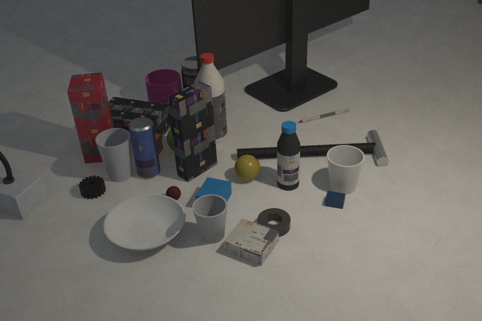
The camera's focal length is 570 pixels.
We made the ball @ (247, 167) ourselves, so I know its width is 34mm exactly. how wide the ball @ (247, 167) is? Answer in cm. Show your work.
Real span ≈ 3.4 cm (given)
No estimate is needed, so the answer is 3.4 cm.
